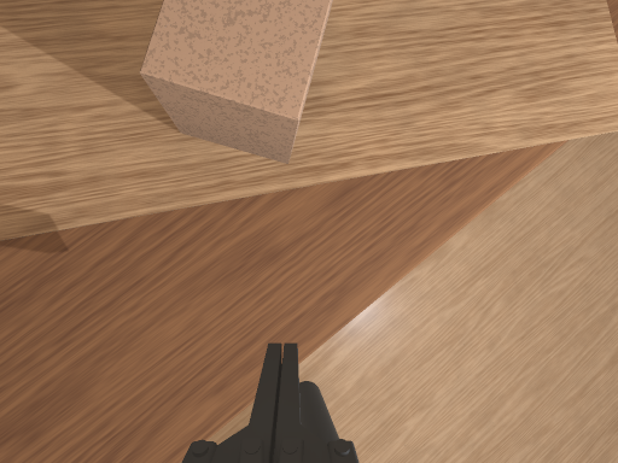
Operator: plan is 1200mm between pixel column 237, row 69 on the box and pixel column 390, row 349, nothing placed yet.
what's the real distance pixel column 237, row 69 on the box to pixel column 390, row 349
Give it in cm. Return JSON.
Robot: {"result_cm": 106.1}
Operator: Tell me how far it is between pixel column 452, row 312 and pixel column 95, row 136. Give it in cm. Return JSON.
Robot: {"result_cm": 111.8}
